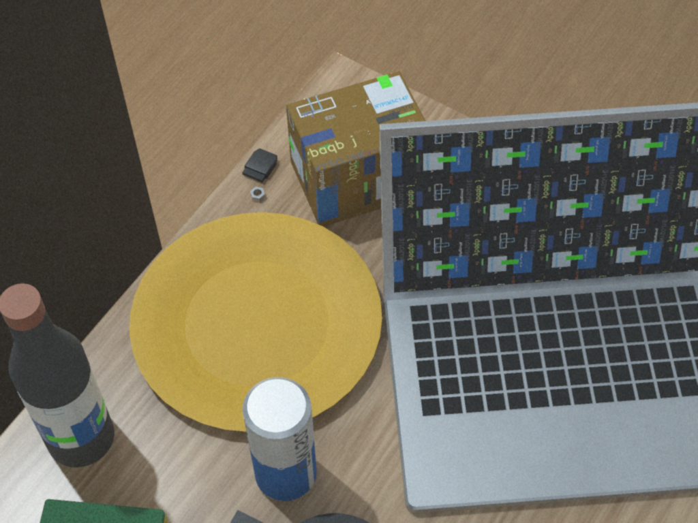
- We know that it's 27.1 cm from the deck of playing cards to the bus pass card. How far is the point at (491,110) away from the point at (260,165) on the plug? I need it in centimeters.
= 122.7
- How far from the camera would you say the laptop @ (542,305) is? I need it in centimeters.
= 116.9
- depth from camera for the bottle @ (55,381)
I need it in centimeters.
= 98
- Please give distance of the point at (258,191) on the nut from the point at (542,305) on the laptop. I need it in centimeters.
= 30
